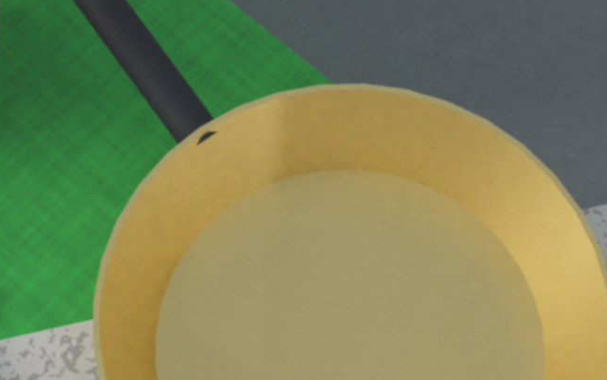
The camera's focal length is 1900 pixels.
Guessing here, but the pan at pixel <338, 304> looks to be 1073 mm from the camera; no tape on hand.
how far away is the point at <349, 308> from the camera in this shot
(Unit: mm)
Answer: 915
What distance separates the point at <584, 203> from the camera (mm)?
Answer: 1611
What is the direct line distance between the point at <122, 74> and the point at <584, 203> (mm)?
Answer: 725
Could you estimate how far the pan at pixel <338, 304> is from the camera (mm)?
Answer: 915
